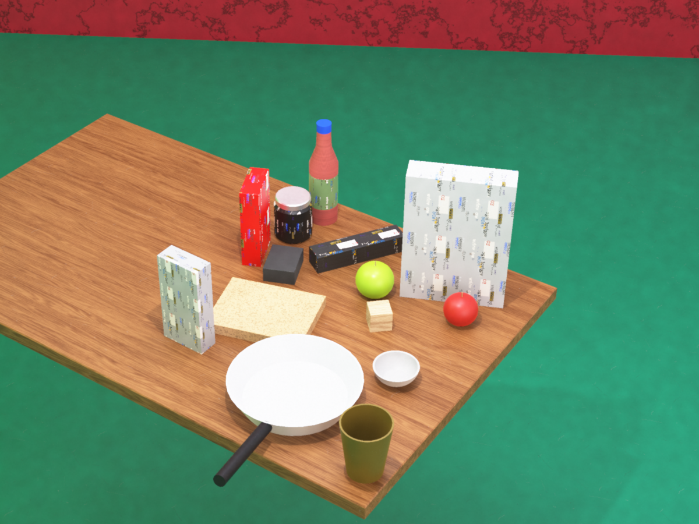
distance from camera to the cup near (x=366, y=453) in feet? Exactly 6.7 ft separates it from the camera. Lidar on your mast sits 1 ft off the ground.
6.7
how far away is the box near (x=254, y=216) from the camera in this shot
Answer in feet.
8.2
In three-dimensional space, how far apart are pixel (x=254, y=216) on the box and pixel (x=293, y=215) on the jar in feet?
0.4
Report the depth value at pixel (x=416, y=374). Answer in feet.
7.4
